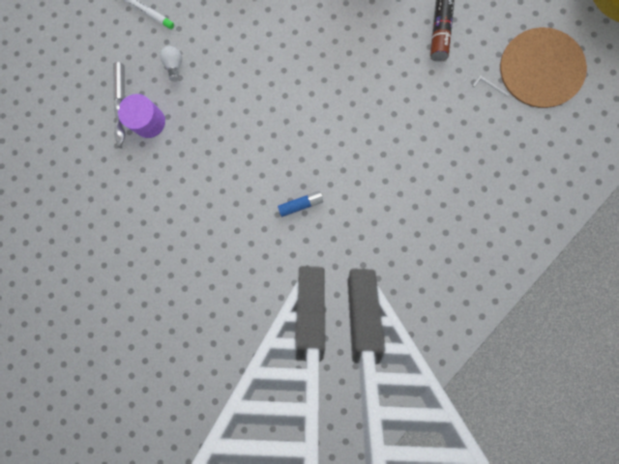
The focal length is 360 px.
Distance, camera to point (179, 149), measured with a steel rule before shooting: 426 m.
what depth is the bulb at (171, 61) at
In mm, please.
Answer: Estimated at 415 mm.
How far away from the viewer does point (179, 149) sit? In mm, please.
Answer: About 426 mm, going by the photo. Is 426 m a typo?
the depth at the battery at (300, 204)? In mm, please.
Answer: I'd estimate 400 mm.
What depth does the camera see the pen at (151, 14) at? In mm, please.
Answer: Depth: 433 mm.
